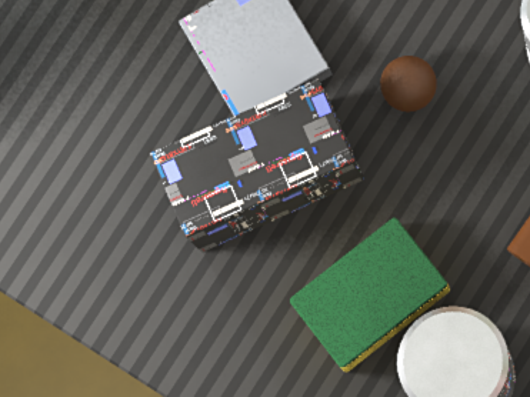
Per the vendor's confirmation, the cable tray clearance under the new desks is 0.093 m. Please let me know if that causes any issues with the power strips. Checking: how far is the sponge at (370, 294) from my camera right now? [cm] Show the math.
Actual size ~ 6.3 cm
Endpoints: (342, 259), (398, 331)
Apparent size = sqrt((398 - 342)**2 + (331 - 259)**2) = 91 px
Focal length ~ 2970 px
Depth = focal length * actual size / apparent size = 2970 * 6.3 / 91 = 205.6 cm
